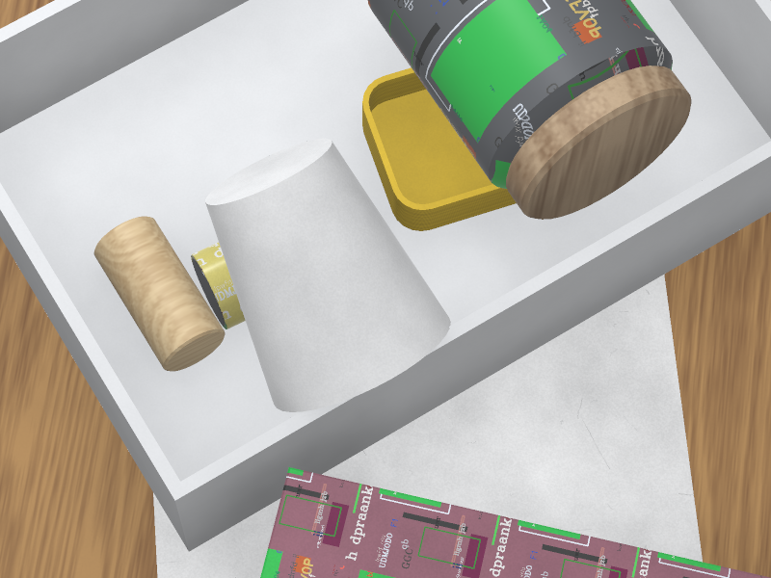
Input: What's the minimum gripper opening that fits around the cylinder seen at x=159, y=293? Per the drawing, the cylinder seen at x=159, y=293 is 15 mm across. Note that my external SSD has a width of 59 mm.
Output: 15 mm
